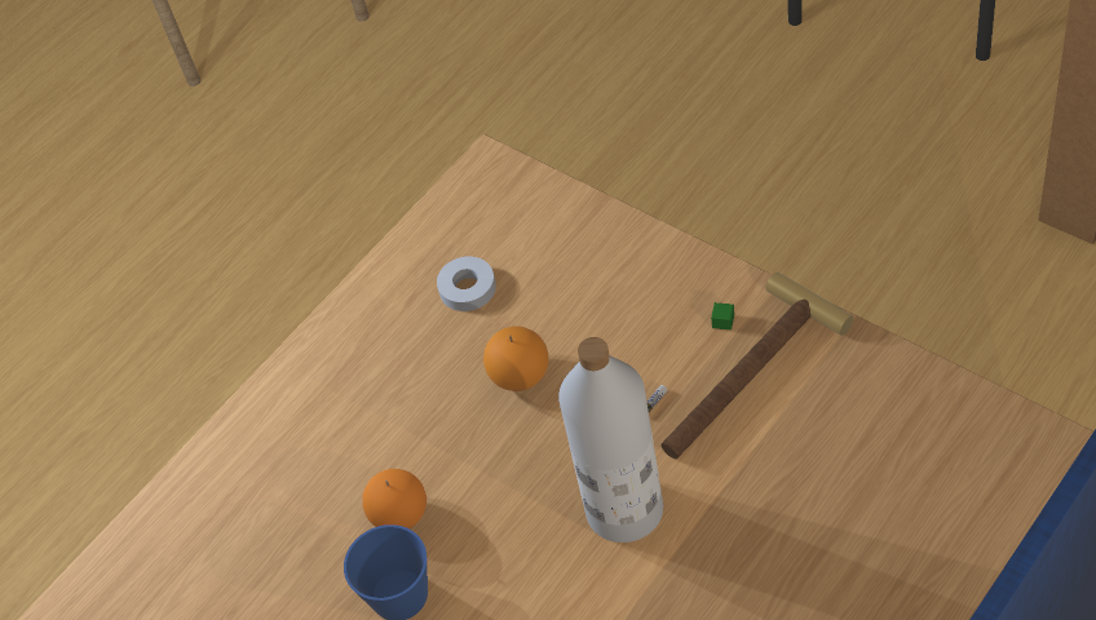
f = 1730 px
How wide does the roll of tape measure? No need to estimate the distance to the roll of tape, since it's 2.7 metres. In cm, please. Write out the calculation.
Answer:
Depth = 270.0 cm (as stated)
Edges: (440, 292), (493, 275)
Size in the image = sqrt((493 - 440)^2 + (292 - 275)^2) = 56 px
Physical size = depth * size in the image / focal length = 270.0 * 56 / 1730 = 8.7 cm
